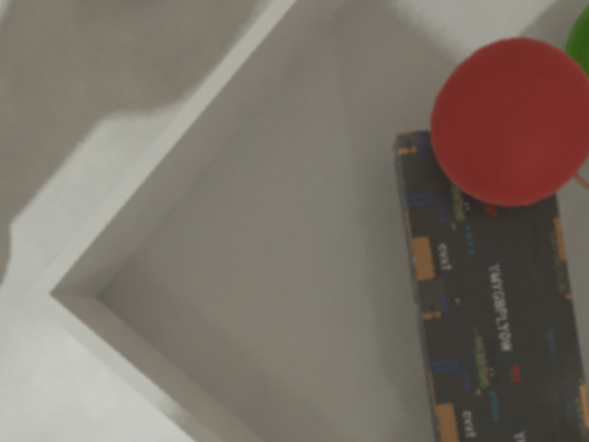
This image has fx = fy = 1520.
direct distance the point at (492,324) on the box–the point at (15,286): 236 millimeters
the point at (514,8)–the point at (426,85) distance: 58 millimeters
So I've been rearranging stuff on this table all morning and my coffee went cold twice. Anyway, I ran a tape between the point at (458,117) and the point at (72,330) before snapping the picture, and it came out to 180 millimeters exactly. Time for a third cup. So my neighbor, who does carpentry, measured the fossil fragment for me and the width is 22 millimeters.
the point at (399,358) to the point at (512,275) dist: 86 millimeters
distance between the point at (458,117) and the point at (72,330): 180 millimeters
